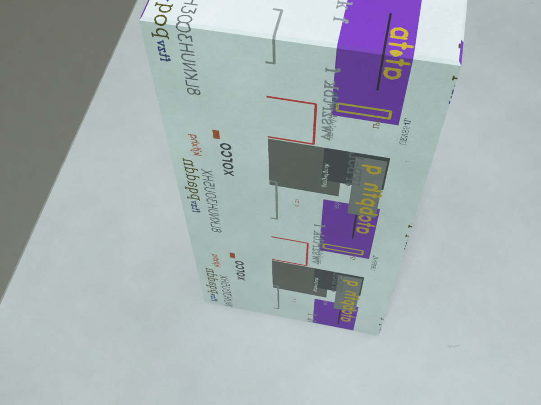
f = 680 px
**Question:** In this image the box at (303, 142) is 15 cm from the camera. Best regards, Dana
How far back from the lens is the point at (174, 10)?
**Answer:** 13 cm.

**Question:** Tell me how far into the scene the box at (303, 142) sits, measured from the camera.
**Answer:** 15 cm.

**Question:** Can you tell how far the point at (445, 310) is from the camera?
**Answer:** 23 cm.

